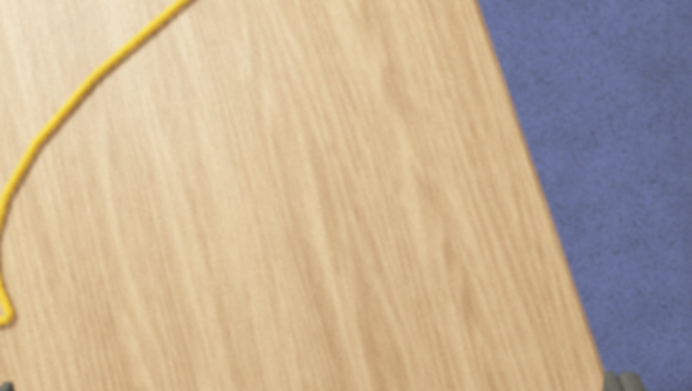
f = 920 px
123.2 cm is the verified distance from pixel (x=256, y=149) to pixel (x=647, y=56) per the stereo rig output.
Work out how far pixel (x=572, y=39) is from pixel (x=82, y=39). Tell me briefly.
Straight line: 121.5 cm.

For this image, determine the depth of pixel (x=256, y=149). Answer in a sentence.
It's 51.3 cm away.

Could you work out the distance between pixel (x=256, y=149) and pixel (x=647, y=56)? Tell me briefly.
Straight line: 123.2 cm.

